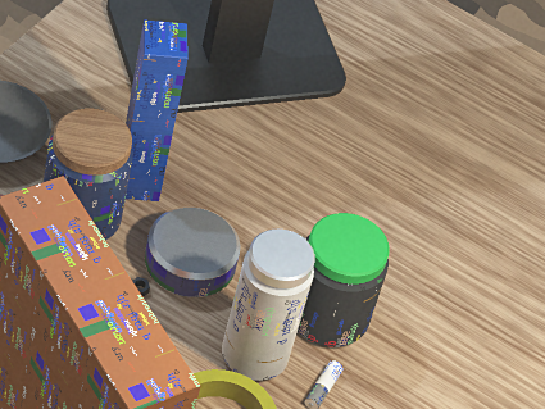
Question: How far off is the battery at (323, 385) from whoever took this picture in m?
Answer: 1.86

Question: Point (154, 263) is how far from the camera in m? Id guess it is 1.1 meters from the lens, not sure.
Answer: 1.9

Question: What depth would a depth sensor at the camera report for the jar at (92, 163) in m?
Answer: 1.85

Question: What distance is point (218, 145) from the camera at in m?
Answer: 2.04

